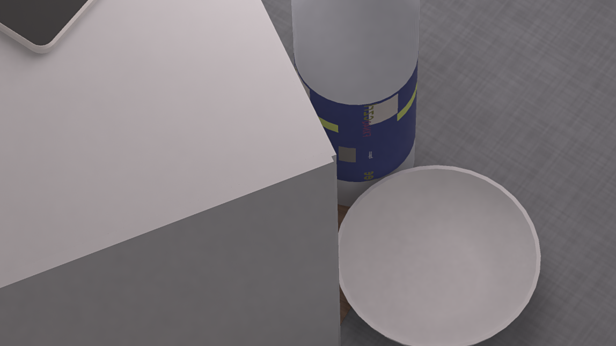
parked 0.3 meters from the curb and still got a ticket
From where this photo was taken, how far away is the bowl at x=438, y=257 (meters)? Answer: about 1.9 meters
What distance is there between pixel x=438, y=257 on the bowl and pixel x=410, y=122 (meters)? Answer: about 0.1 meters
